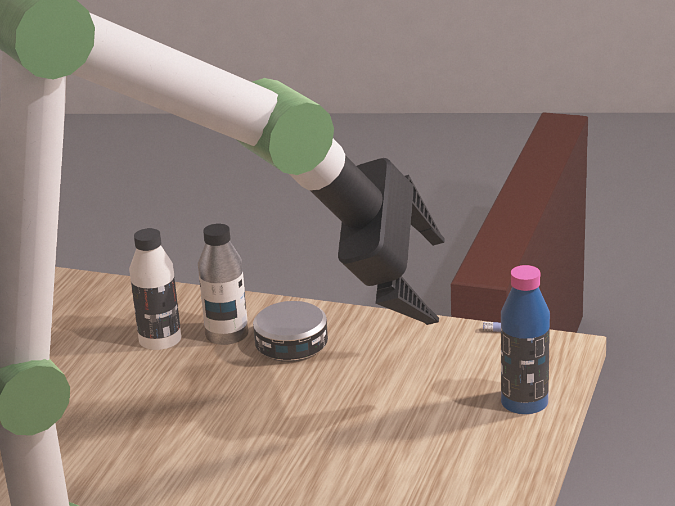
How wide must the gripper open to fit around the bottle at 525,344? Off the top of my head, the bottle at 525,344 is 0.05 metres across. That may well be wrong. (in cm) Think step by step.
Depth ≈ 162.8 cm
Opposite edges: (500, 339), (549, 339)
Size in pixels = 549 - 500 = 49 px
Focal length ≈ 1550 px
Real size = depth * size in pixels / focal length = 162.8 * 49 / 1550 = 5.1 cm
